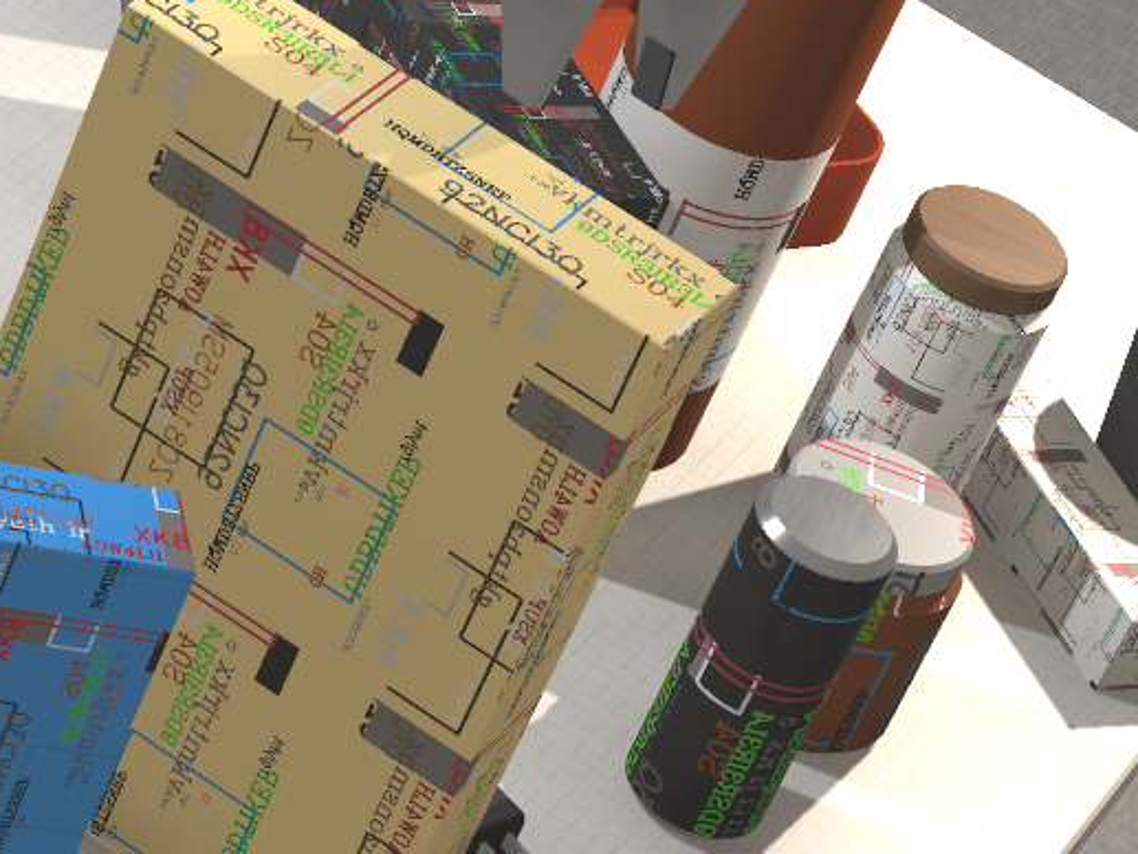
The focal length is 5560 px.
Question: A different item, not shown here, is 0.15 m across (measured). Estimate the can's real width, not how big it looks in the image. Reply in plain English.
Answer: Around 0.05 m, I'd say.

